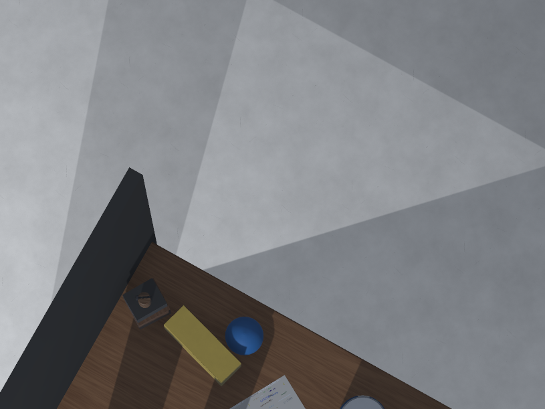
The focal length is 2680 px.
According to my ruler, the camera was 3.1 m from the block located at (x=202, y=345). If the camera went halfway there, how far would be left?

1.55 m

